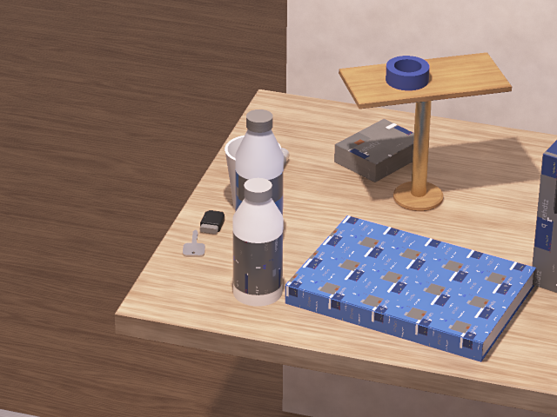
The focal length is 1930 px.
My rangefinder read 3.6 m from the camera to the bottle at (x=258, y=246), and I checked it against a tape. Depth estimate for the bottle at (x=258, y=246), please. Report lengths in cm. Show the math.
Depth ≈ 360.0 cm (given)
No estimate is needed, so the answer is 360.0 cm.
